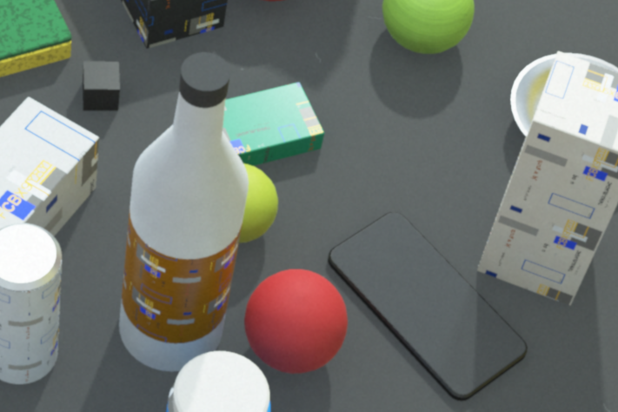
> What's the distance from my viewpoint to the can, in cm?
Measured from the camera, the can is 120 cm away.
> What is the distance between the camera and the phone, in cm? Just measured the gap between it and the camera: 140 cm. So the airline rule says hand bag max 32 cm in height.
The camera is separated from the phone by 140 cm.
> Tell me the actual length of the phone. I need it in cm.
The overall length of the phone works out to 16 cm.
